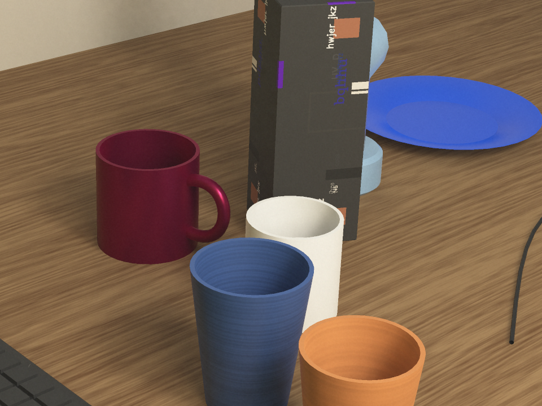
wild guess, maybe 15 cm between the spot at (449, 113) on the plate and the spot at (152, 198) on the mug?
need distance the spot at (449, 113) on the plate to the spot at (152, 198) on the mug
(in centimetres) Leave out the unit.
43.3
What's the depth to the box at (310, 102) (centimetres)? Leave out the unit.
102.4
